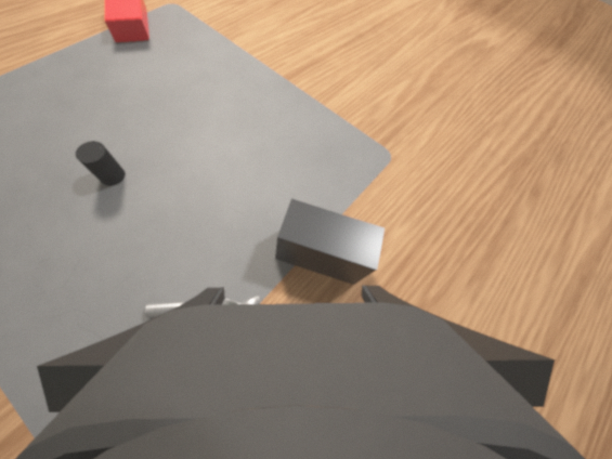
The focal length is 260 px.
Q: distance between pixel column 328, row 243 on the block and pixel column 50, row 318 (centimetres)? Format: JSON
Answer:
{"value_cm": 18.5}
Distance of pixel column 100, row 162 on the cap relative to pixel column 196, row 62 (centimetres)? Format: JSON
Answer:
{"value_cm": 16.2}
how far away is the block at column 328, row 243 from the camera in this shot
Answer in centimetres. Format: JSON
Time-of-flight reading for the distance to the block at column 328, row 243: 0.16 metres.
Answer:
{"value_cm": 16}
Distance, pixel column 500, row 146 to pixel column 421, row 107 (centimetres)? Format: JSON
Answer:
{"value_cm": 8.9}
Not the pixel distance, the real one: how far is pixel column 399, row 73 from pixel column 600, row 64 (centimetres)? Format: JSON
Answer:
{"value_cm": 29.1}
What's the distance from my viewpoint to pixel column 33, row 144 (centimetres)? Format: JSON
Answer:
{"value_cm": 20.6}
